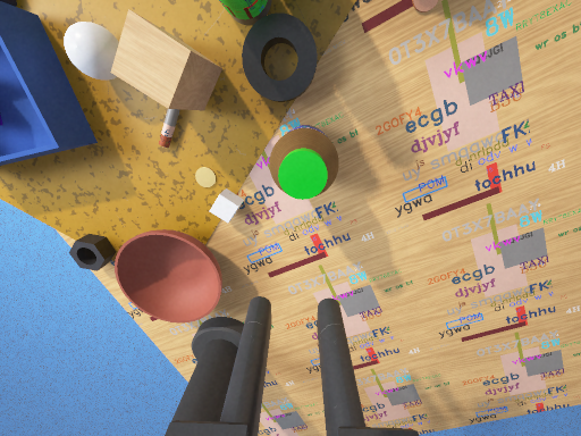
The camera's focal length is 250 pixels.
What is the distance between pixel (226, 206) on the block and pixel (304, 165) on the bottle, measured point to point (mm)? 139
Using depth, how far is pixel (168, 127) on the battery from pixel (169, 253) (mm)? 152
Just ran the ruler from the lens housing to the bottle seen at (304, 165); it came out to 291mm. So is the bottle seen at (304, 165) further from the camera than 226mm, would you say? Yes
